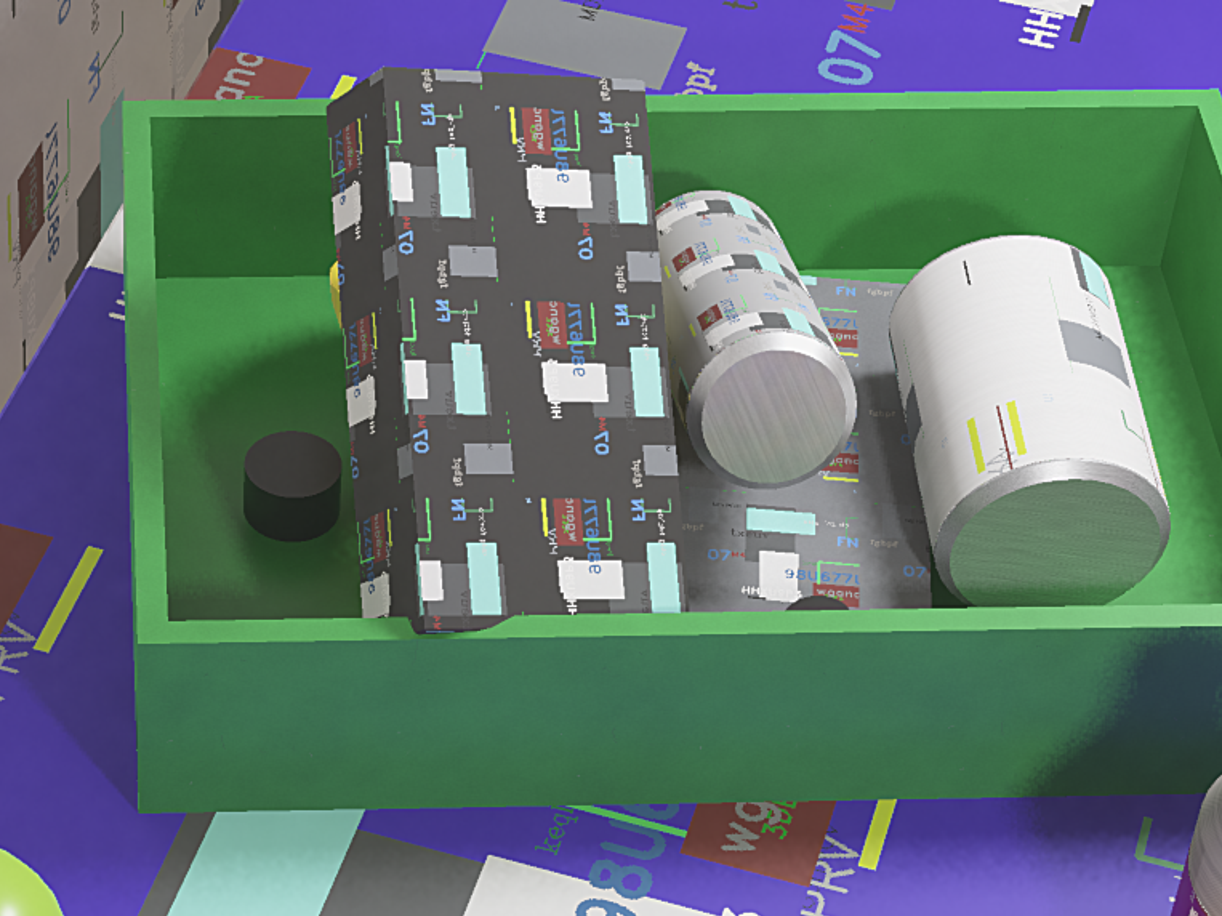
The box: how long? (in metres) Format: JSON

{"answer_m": 0.167}

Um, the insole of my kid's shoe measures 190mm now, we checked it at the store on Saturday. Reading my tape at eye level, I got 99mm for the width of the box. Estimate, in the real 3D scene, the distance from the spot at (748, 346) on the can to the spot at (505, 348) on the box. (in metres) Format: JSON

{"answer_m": 0.077}

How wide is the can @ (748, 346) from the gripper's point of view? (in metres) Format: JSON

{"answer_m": 0.05}

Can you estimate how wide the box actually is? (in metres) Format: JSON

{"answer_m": 0.099}

